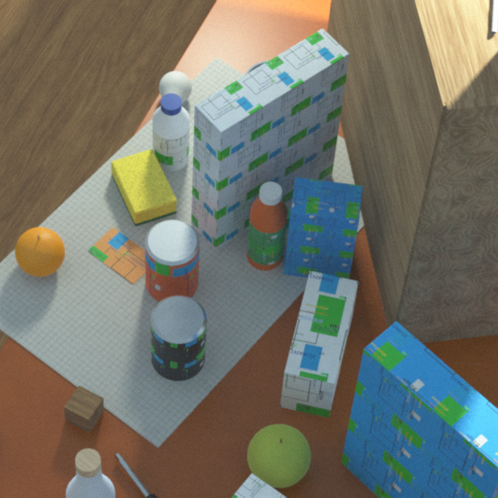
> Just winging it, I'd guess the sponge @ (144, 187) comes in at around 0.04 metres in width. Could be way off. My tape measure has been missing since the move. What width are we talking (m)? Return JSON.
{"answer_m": 0.07}
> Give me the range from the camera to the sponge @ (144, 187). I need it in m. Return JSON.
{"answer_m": 2.5}
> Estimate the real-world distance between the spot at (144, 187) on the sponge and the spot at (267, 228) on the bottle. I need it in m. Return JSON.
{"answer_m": 0.22}
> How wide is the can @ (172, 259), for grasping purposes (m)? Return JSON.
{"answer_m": 0.07}
